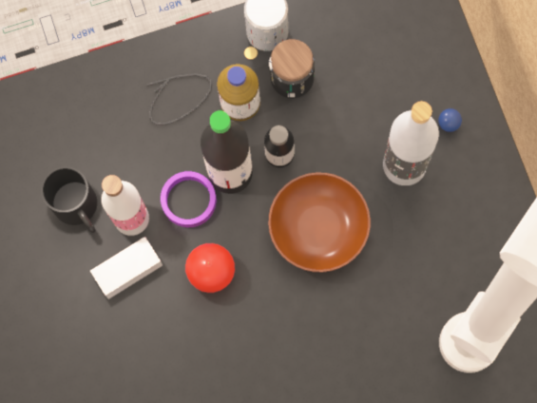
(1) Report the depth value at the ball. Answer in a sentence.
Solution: The depth at the ball is 2.13 m.
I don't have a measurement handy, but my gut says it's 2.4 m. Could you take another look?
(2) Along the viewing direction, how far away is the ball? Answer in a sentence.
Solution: The ball is at a depth of 2.13 m.
